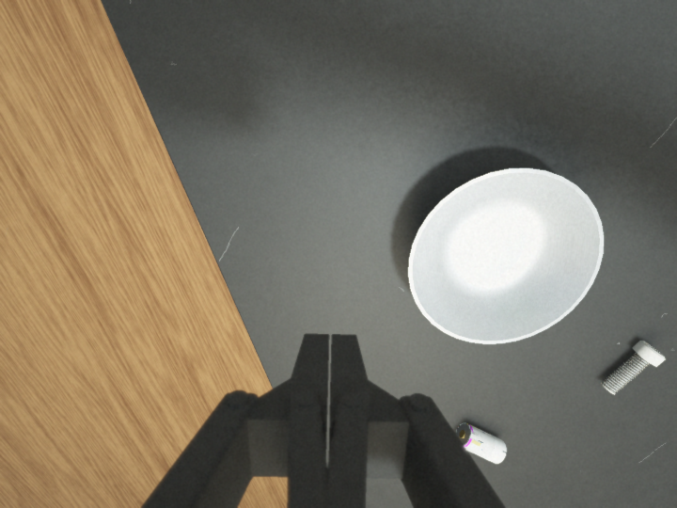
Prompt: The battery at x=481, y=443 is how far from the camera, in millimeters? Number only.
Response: 423

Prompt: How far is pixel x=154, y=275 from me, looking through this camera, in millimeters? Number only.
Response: 1119

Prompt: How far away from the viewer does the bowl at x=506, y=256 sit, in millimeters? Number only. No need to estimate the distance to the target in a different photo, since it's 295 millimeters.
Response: 356

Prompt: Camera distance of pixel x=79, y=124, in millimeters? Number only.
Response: 957

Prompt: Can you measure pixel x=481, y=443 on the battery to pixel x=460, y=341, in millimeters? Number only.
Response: 122

